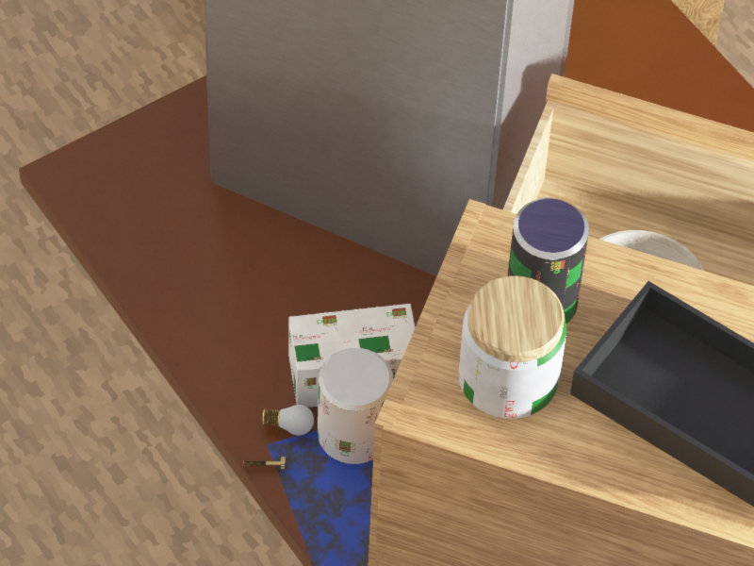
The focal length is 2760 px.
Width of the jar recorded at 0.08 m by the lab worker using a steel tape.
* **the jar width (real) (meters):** 0.08
